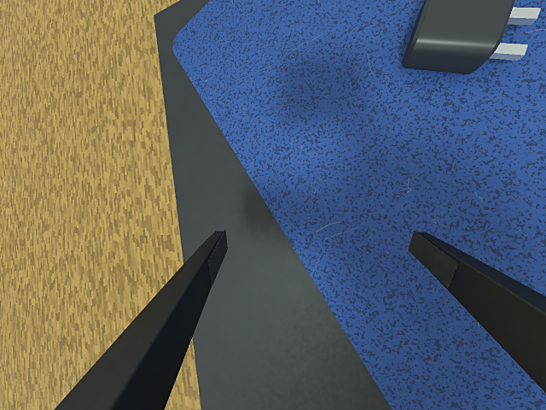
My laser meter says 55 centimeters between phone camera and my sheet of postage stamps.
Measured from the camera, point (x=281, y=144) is 16 centimeters away.
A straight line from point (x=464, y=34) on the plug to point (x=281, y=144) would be 12 centimeters long.
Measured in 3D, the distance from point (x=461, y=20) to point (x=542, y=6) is 7 centimeters.
